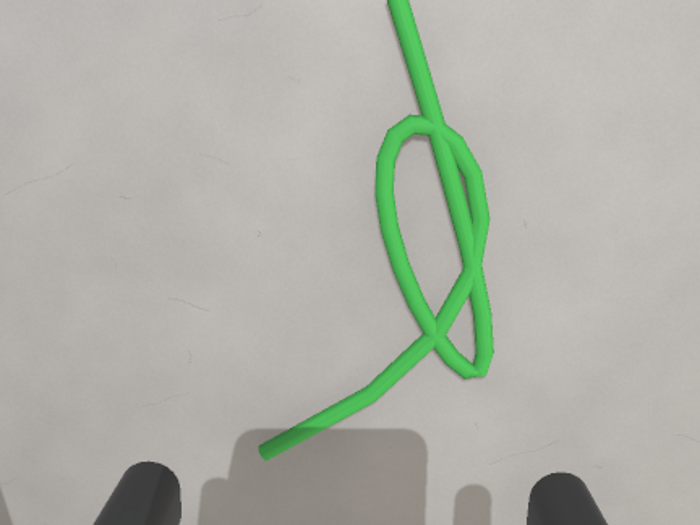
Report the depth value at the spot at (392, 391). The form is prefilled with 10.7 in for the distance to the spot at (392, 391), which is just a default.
8.6 in
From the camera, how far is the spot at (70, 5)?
7.5 in
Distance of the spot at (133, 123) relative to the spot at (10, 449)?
4.8 in
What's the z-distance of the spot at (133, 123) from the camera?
7.8 in
